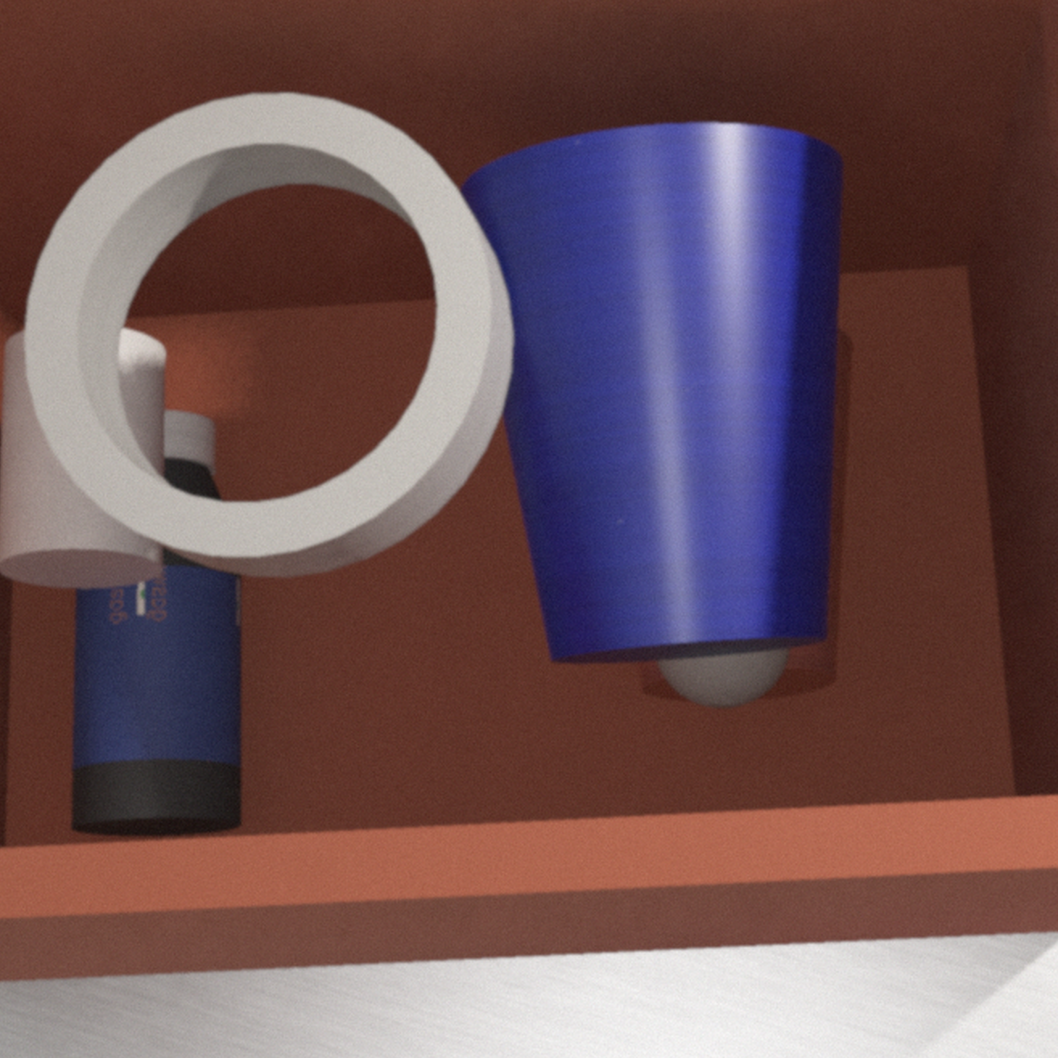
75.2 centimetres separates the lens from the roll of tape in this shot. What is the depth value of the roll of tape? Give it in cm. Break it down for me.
Distance from the camera = 75.2 cm (your figure)
No estimate is needed, so the answer is 75.2 cm.
